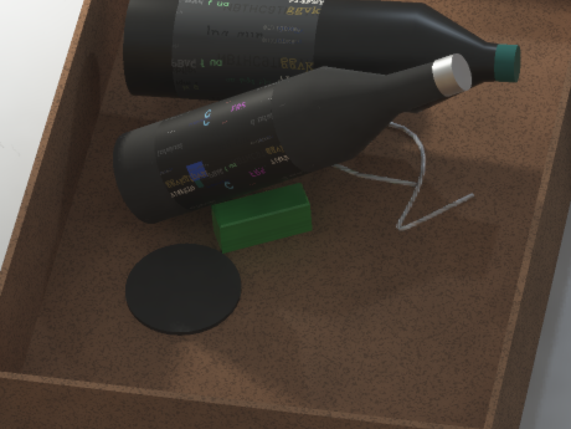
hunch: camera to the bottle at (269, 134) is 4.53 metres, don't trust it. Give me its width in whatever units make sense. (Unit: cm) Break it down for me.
Distance ≈ 453.9 cm
Endpoints: (278, 81), (308, 173)
Size in the image = √((308 - 278)² + (173 - 81)²) = 97 px
Focal length ≈ 5810 px
Physical size = distance × size in the image / focal length = 453.9 × 97 / 5810 = 7.6 cm
